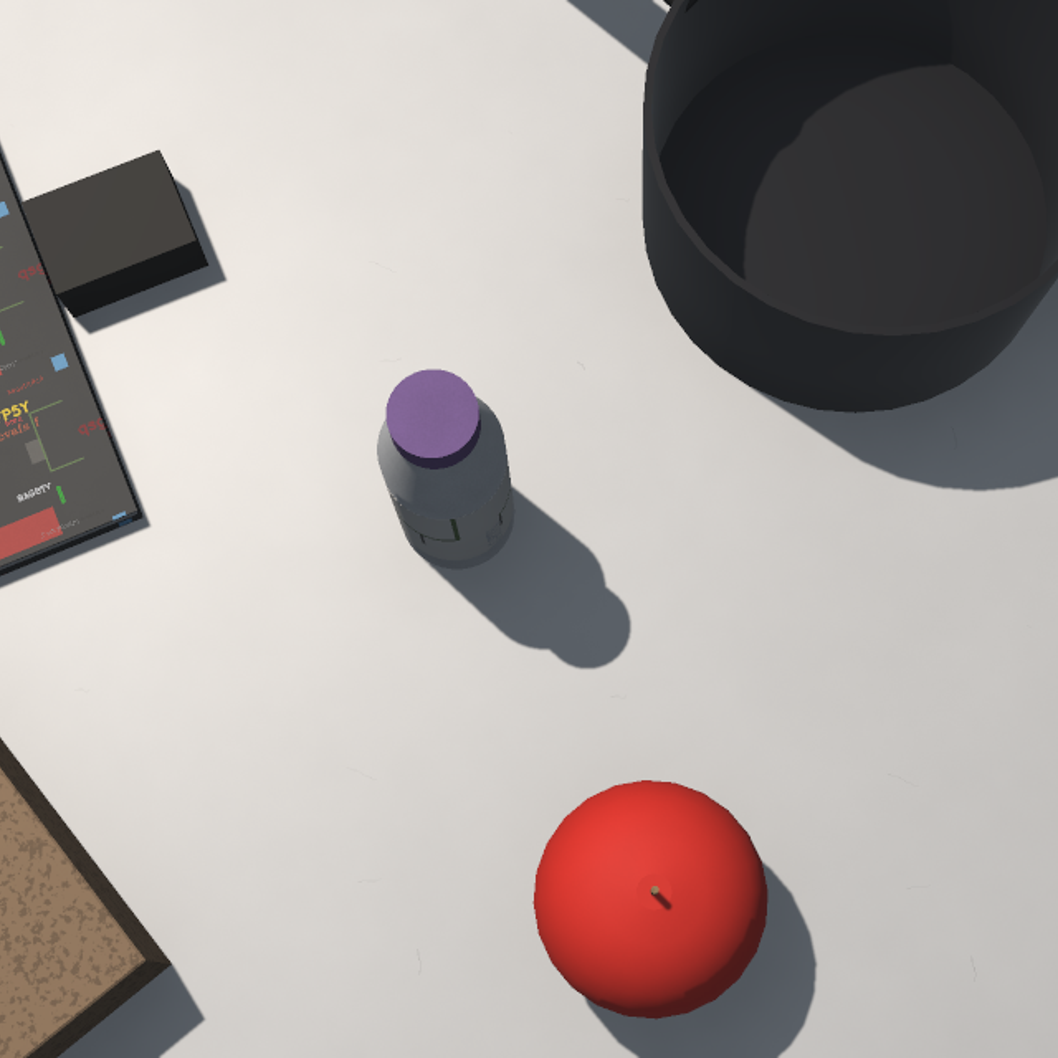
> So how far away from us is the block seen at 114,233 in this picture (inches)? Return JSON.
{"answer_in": 29.2}
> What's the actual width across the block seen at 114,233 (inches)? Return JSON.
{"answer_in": 2.2}
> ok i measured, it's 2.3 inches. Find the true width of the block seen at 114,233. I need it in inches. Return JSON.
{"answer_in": 2.3}
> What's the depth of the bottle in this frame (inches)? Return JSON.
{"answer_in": 25.6}
